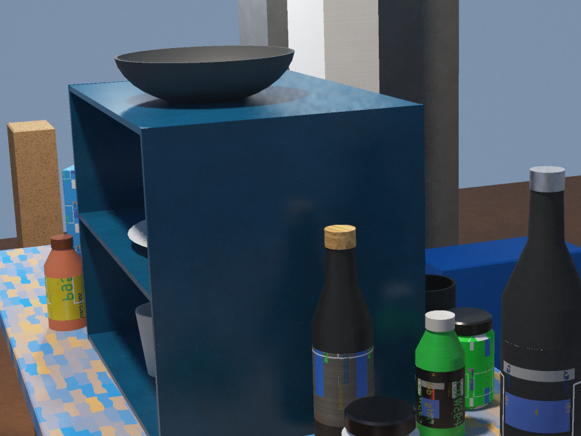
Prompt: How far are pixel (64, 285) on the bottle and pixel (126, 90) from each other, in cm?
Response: 31.5 cm

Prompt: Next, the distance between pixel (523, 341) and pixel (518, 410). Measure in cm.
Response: 6.5 cm

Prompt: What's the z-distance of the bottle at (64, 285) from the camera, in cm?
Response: 153.6 cm

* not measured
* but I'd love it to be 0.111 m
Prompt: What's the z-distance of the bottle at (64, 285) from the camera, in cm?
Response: 153.6 cm

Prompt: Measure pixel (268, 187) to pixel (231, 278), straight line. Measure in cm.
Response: 9.7 cm

